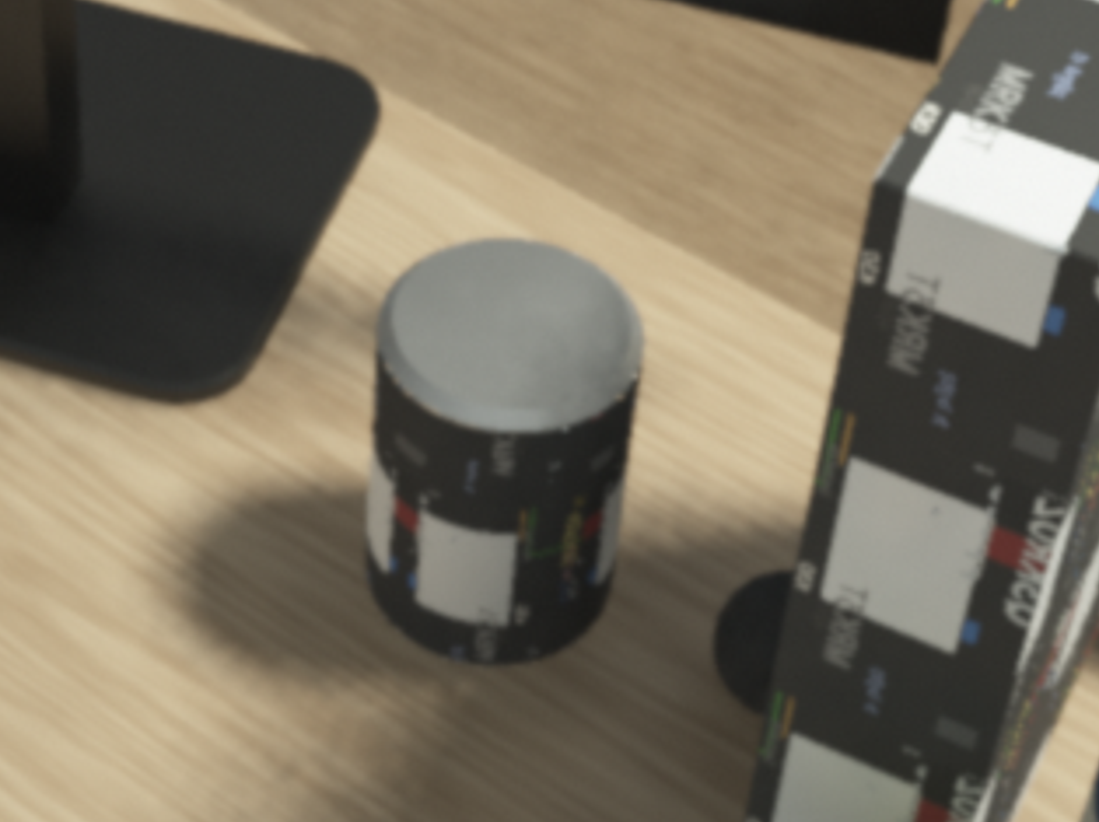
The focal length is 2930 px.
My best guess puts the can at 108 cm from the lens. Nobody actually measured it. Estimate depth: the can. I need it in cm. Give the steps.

Real size: about 12.5 cm
Edges: (493, 667), (514, 240)
Apparent size = sqrt((514 - 493)^2 + (667 - 240)^2) = 428 px
Depth = focal length * real size / apparent size = 2930 * 12.5 / 428 = 85.6 cm
